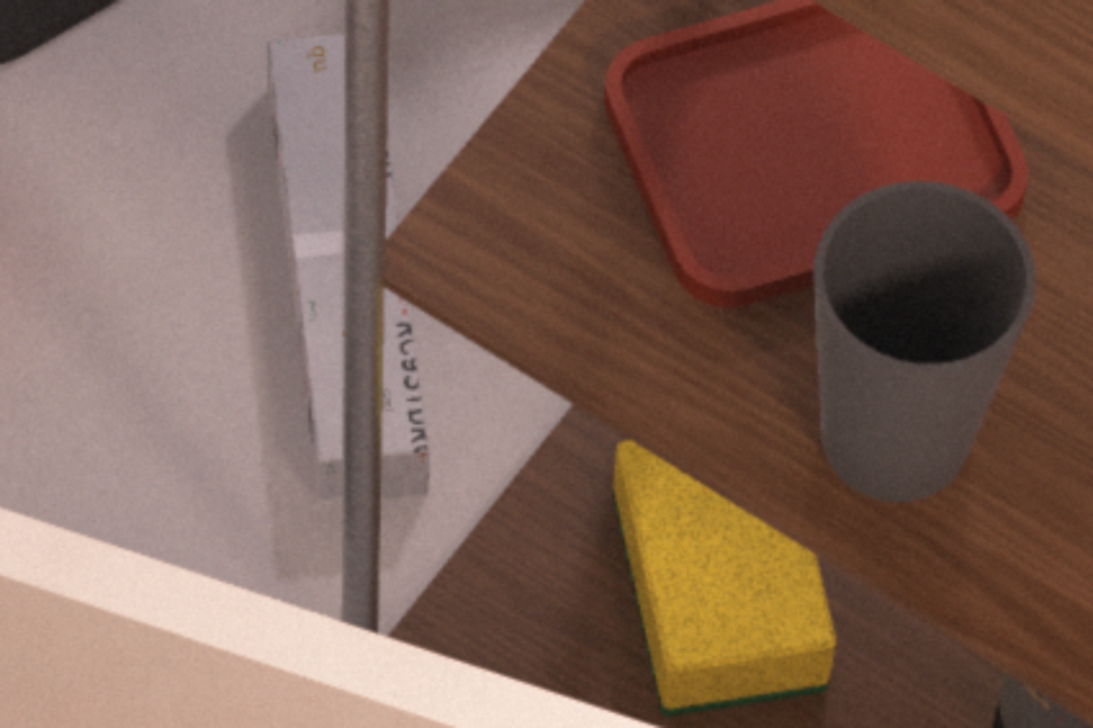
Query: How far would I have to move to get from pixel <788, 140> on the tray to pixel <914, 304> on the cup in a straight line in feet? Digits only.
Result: 0.3
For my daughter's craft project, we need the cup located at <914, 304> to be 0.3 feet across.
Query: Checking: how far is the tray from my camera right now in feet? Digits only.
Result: 6.4
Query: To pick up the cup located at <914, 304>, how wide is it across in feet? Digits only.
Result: 0.2
